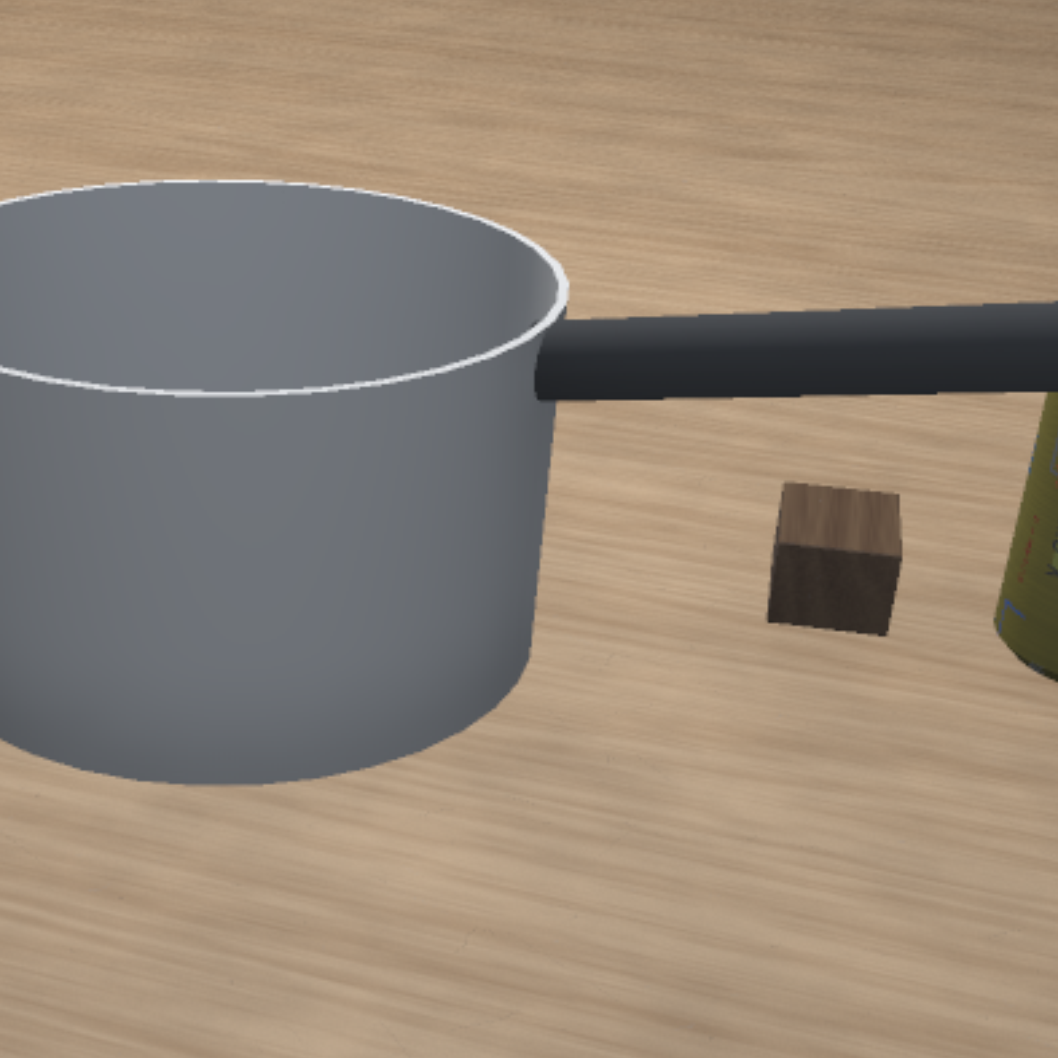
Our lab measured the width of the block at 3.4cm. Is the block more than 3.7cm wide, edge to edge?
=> No.
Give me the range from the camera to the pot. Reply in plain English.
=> The camera is 38.3cm from the pot.
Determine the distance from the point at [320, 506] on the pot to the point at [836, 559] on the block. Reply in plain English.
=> It comes to 16.9cm.
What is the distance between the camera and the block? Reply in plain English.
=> That's 48.5cm.
